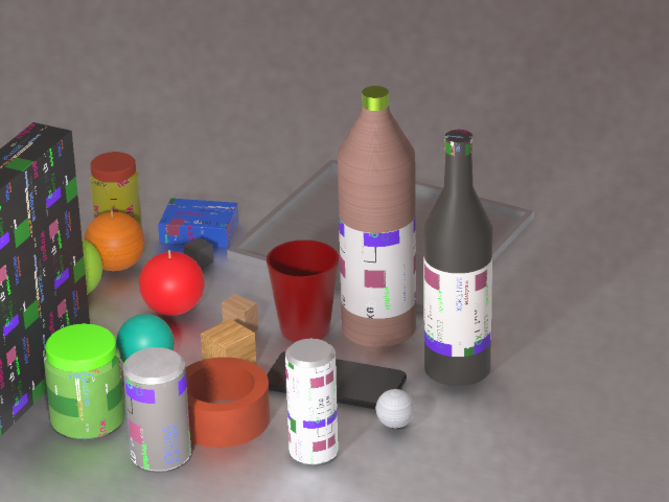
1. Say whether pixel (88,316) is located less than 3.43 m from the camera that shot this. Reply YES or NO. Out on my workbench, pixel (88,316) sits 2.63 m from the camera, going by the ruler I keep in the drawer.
YES
